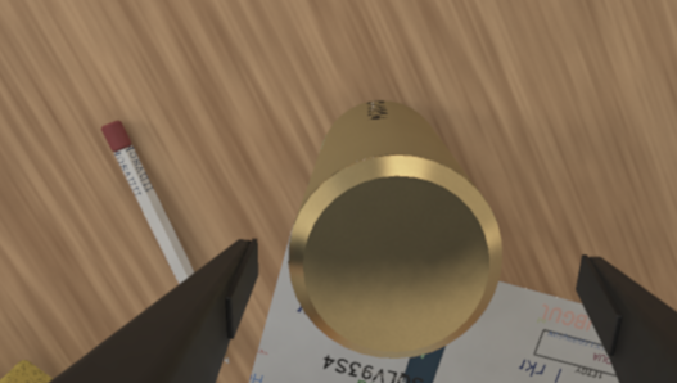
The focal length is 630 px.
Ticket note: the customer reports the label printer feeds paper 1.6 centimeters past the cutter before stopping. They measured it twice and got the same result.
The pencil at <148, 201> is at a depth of 28.2 centimeters.
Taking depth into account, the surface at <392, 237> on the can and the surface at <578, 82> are 16.3 centimeters apart.
